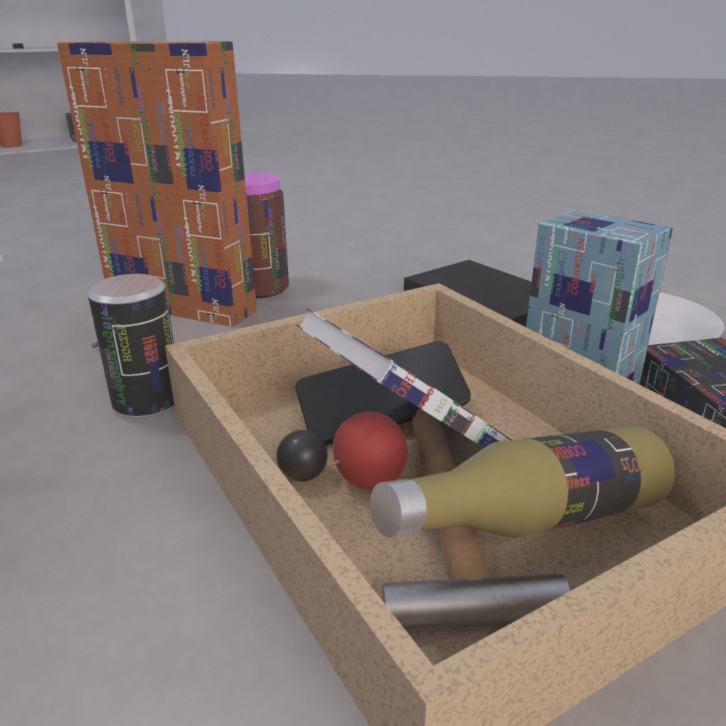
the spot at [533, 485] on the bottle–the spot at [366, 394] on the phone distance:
22.5 centimetres
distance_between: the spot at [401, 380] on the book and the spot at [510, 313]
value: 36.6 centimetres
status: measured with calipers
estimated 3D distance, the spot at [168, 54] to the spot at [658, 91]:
315.7 centimetres
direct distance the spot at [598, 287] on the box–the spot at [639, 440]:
15.4 centimetres
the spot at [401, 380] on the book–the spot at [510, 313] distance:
36.6 centimetres
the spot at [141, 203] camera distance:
70.1 centimetres
